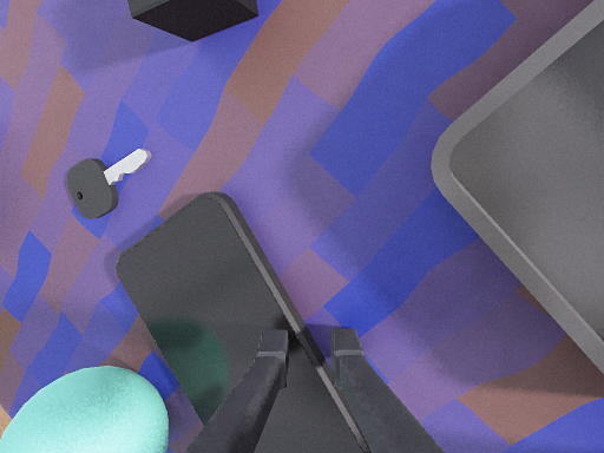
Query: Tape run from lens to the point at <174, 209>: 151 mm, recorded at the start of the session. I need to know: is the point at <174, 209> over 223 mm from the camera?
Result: no
